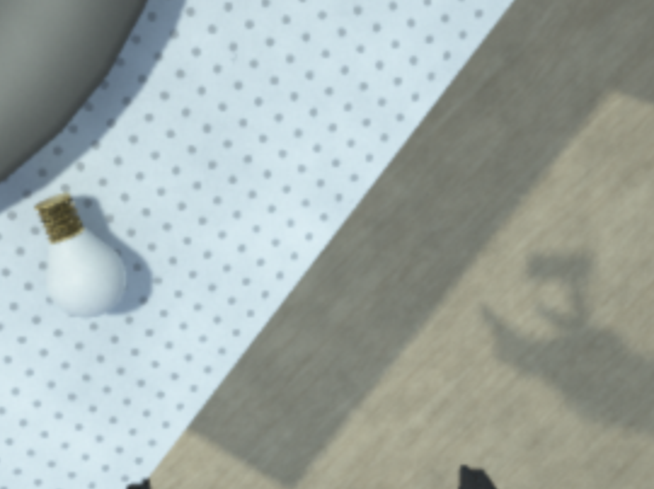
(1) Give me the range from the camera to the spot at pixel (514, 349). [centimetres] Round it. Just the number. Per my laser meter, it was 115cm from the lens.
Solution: 115
